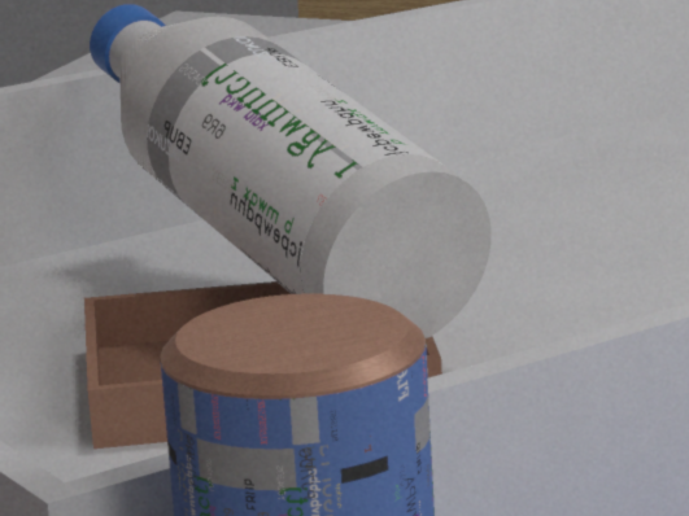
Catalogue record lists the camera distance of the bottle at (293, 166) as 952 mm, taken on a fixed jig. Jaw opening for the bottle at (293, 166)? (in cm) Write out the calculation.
Depth = 95.2 cm (from the question)
Endpoints: (227, 237), (336, 87)
Size in the image = √((336 − 227)² + (237 − 87)²) = 185 px
Focal length ≈ 2650 px
True size = depth × size in the image / focal length = 95.2 × 185 / 2650 = 6.6 cm
